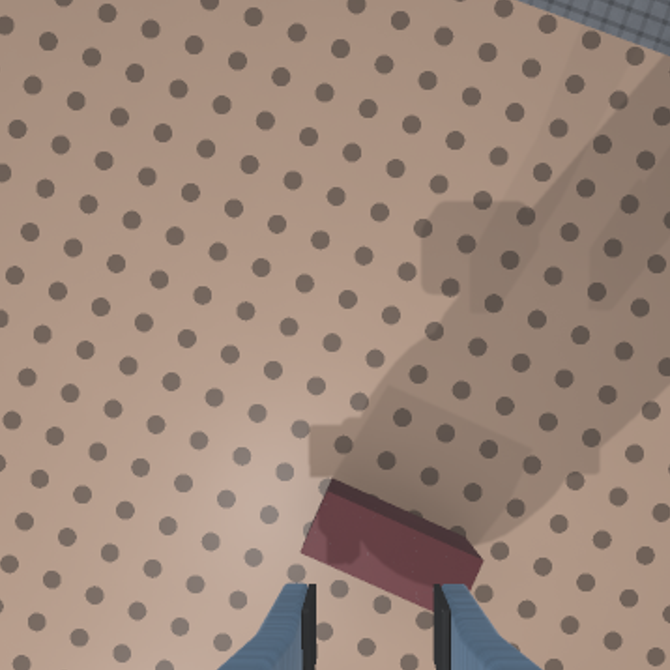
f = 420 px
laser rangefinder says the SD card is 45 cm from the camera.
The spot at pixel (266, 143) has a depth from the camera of 21 cm.
